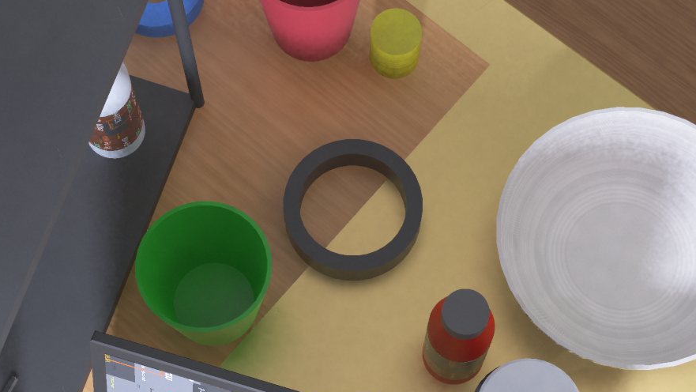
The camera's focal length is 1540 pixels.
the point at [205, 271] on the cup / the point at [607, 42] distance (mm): 1214
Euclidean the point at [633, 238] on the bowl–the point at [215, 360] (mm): 310
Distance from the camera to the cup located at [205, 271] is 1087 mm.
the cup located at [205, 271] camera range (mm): 1087
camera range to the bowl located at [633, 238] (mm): 1097
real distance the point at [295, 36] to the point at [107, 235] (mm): 194
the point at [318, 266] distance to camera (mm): 1079
